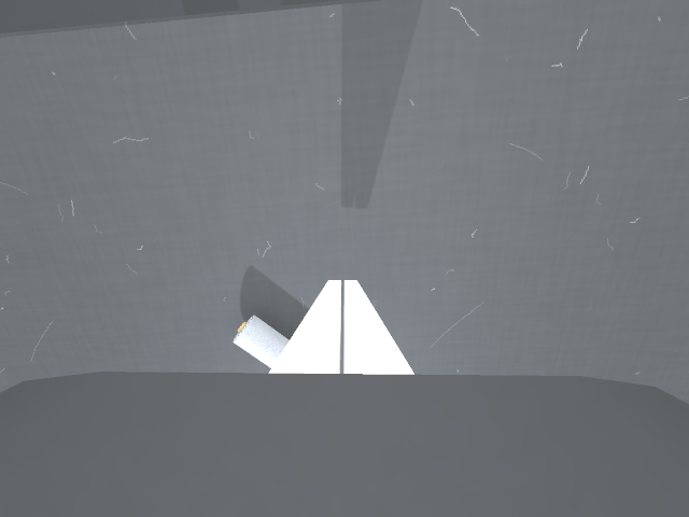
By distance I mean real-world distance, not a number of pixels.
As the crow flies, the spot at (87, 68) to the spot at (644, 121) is 0.198 meters.
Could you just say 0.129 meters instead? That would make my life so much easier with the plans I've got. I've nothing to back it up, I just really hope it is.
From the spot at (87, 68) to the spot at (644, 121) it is 0.198 meters.
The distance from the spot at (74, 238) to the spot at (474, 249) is 0.172 meters.
